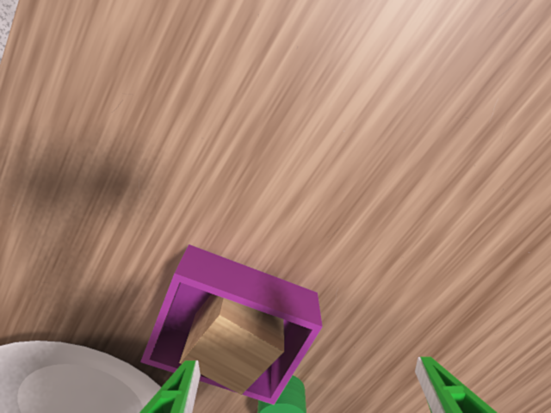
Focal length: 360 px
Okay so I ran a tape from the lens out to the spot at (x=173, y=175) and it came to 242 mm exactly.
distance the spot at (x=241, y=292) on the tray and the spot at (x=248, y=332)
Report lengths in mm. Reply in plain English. 27 mm
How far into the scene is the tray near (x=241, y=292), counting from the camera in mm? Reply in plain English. That's 239 mm.
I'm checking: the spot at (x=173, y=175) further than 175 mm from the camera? Yes.
